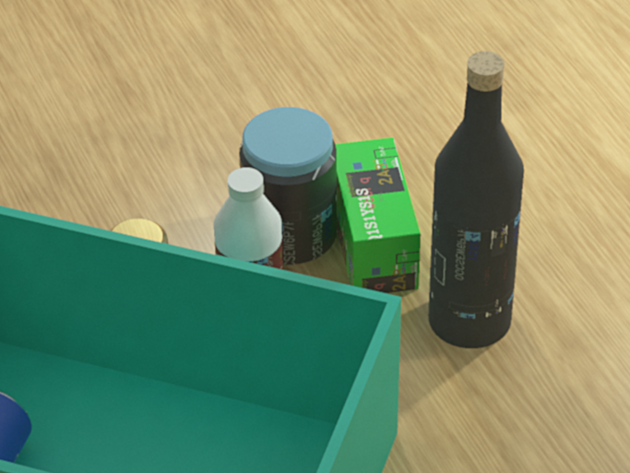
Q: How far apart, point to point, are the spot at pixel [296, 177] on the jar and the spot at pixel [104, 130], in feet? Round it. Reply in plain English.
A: The spot at pixel [296, 177] on the jar and the spot at pixel [104, 130] are 1 foot apart.
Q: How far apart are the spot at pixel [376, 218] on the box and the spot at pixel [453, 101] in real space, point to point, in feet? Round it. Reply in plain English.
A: Measured point to point, the spot at pixel [376, 218] on the box and the spot at pixel [453, 101] are 1 foot apart.
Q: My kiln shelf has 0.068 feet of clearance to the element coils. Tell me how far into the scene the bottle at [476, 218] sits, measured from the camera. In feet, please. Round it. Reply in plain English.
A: The bottle at [476, 218] sits 6 feet from the camera.
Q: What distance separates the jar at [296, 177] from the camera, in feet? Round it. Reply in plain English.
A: The distance from the camera to the jar at [296, 177] is 6 feet.
